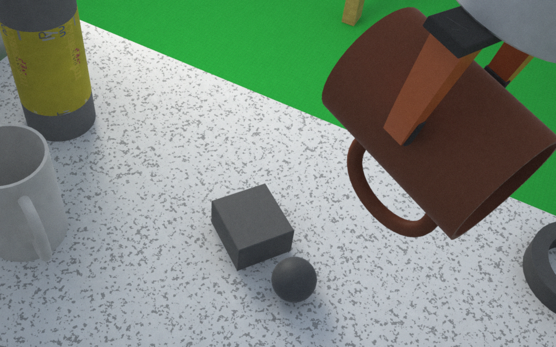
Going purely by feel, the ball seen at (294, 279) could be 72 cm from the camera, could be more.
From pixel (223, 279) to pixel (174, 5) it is 146.8 cm.
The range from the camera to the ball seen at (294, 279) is 58.9 cm.
